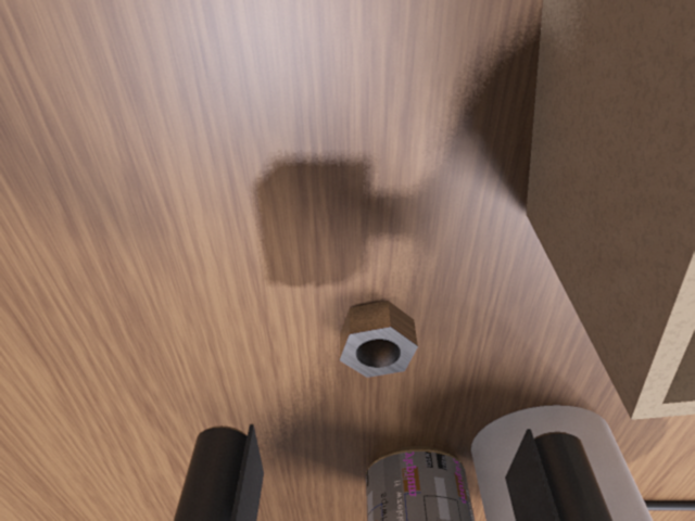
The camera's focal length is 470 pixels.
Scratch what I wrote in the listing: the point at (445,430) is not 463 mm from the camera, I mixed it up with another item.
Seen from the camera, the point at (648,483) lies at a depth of 266 mm.
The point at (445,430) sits 232 mm from the camera.
